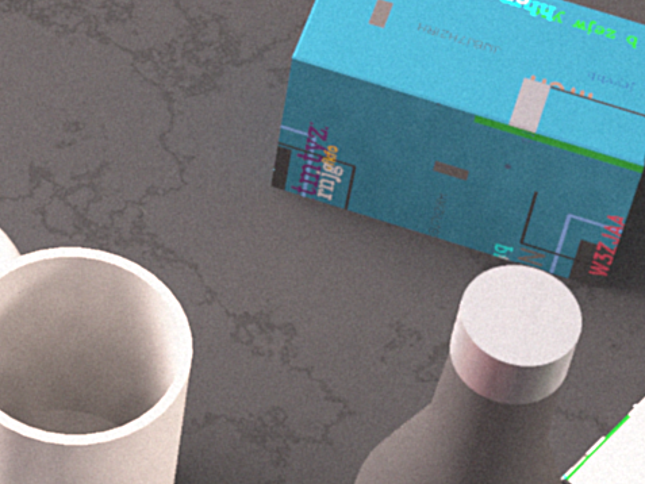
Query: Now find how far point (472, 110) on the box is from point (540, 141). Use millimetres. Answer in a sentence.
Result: The 3D distance between point (472, 110) on the box and point (540, 141) comes to 25 mm.
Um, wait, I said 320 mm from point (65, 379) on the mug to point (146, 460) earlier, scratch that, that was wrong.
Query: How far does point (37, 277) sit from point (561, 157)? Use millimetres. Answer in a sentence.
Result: The segment joining point (561, 157) and point (37, 277) has a length of 189 mm.
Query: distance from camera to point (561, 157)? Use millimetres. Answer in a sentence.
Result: The z-distance from the camera to point (561, 157) is 923 mm.
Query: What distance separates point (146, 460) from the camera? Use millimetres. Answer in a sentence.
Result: Measured from the camera, point (146, 460) is 826 mm away.
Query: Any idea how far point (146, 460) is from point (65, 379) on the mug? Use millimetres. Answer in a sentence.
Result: Going straight from point (65, 379) on the mug to point (146, 460) covers 78 mm.
